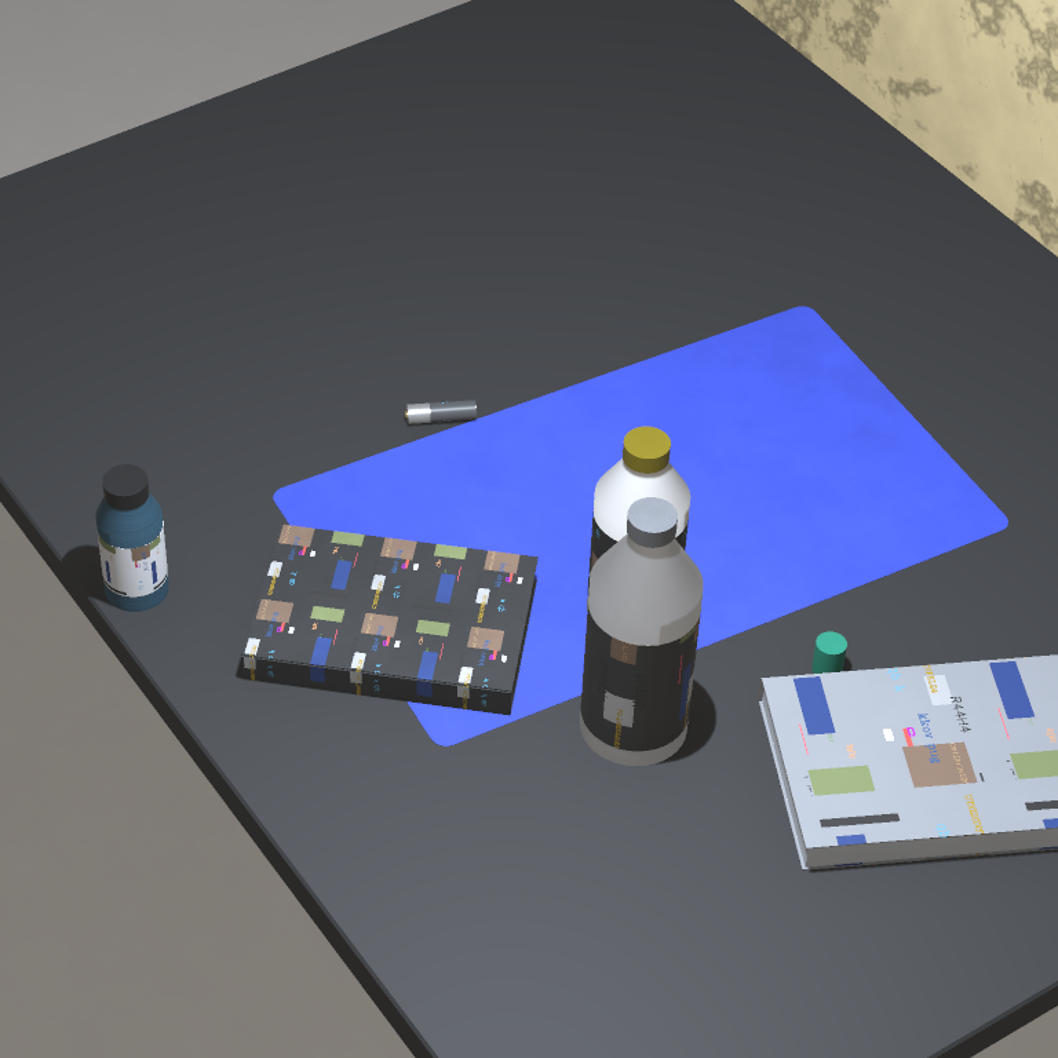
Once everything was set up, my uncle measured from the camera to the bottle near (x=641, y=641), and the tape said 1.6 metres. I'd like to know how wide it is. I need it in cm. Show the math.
Distance ≈ 160.0 cm (as stated)
Edge pixels: (587, 627), (697, 636)
Span in pixels = √((697 - 587)² + (636 - 627)²) = 110 px
Focal length ≈ 2660 px
True span = distance · span in pixels / focal length = 160.0 · 110 / 2660 = 6.6 cm
